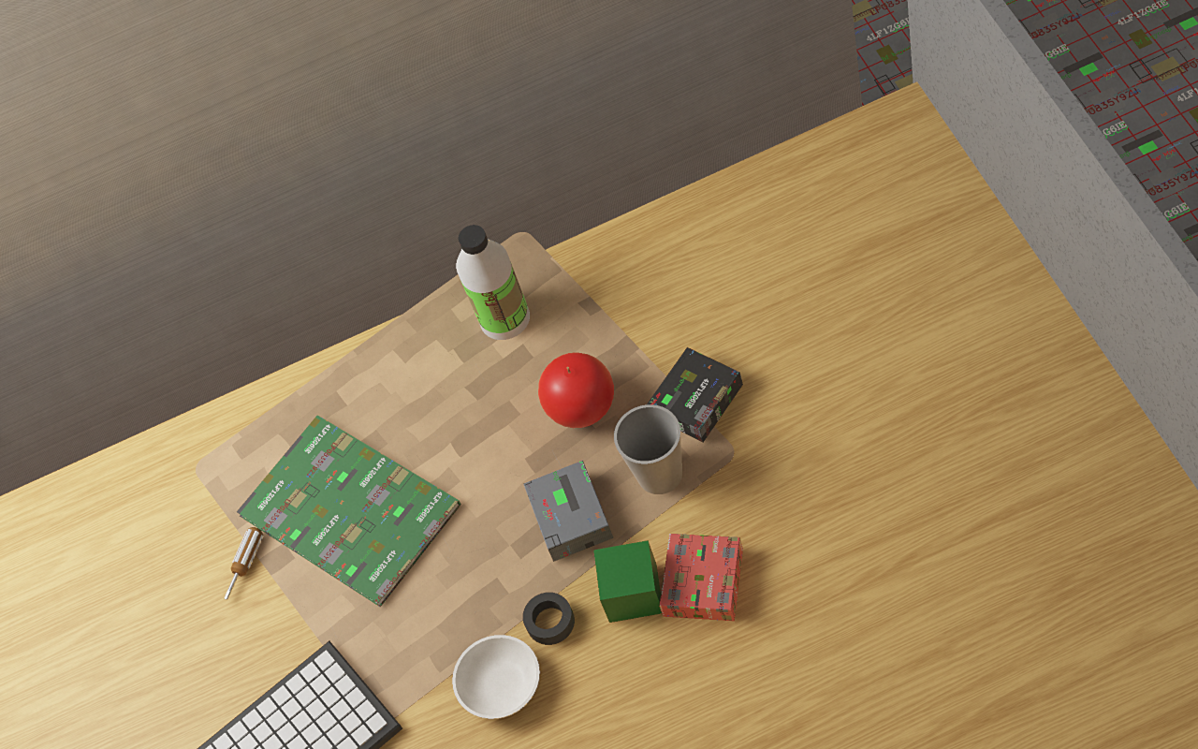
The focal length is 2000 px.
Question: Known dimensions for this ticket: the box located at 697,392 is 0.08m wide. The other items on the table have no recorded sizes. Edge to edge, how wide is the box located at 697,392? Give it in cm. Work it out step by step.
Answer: Physical size ≈ 8.0 cm (as stated)
No estimate is needed, so the answer is 8.0 cm.
